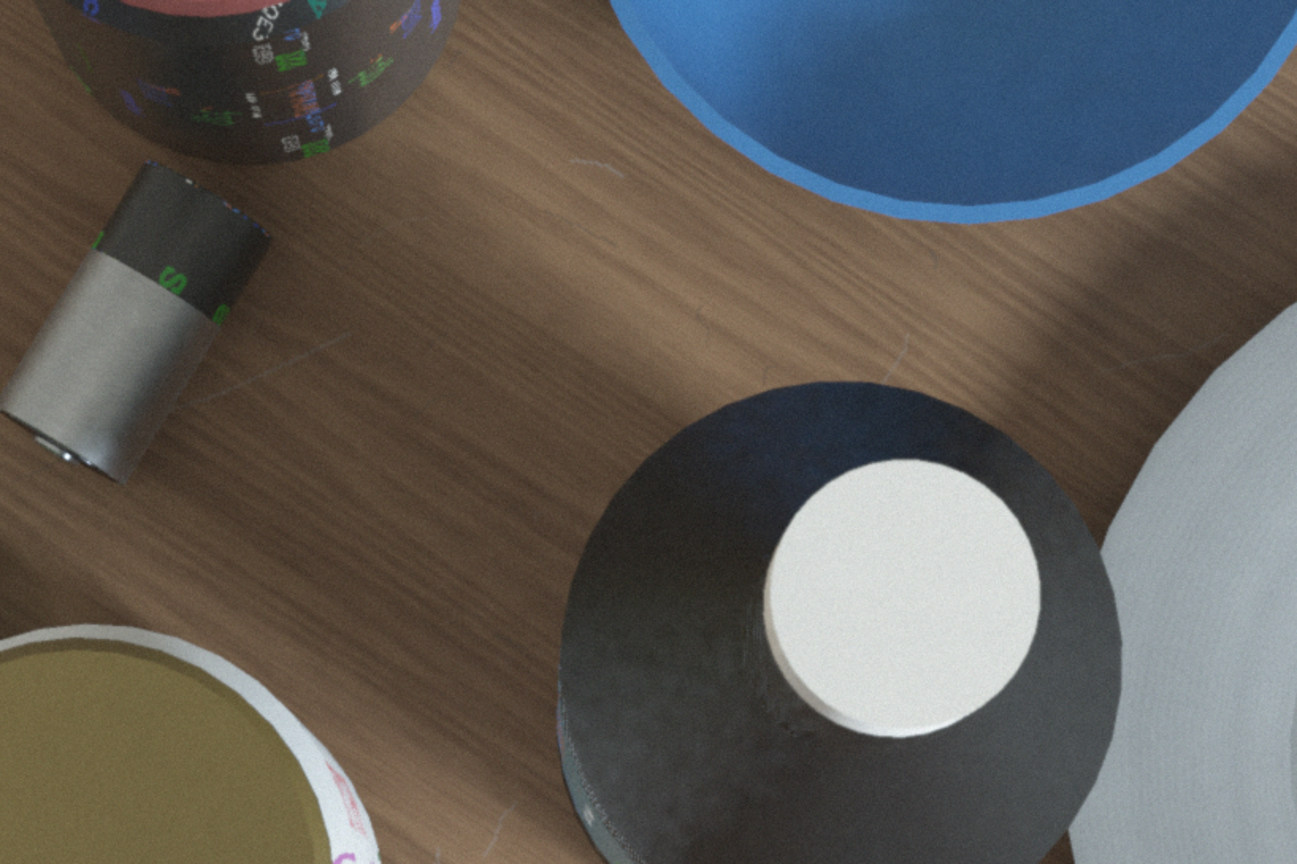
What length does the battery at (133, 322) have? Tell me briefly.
Around 2in long.
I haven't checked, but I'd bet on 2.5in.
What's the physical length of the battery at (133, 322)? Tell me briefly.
around 2in
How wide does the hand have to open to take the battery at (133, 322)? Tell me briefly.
About 1in across.
